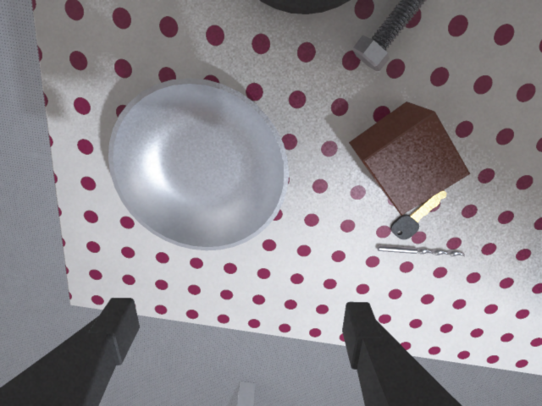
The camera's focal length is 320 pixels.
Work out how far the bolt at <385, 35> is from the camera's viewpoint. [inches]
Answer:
7.1 inches
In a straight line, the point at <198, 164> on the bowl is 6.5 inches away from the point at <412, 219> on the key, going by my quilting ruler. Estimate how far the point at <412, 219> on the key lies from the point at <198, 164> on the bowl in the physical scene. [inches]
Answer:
6.5 inches
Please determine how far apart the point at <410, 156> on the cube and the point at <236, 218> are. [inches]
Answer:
4.9 inches
